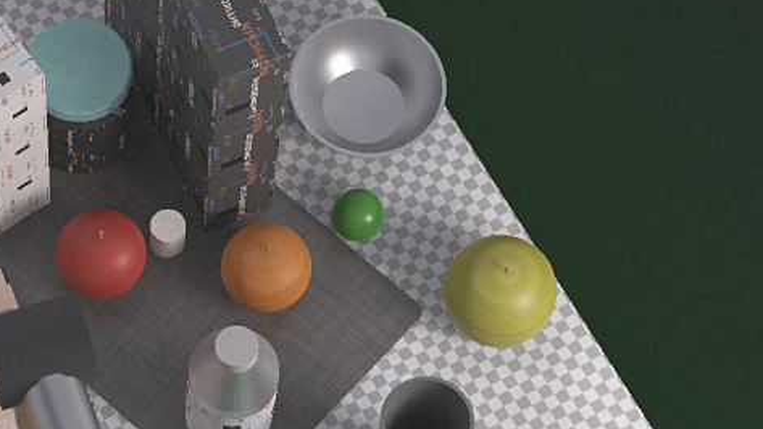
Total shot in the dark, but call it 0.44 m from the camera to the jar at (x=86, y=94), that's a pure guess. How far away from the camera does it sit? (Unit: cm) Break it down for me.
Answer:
Physical span ≈ 6.6 cm
Edge pixels: (47, 101), (136, 85)
Span in pixels = sqrt((136 - 47)^2 + (101 - 85)^2) = 90 px
Focal length ≈ 2930 px
Distance from the camera = focal length * physical span / span in pixels = 2930 * 6.6 / 90 = 214.9 cm
